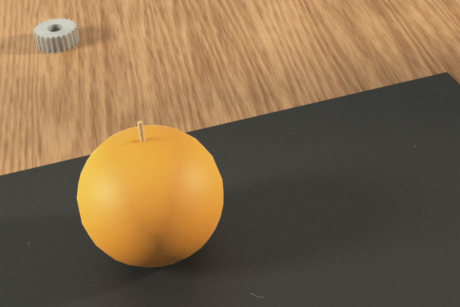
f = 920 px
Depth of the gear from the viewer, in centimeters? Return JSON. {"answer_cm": 63.3}
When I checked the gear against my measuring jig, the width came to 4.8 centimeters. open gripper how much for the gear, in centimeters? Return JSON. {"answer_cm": 4.8}
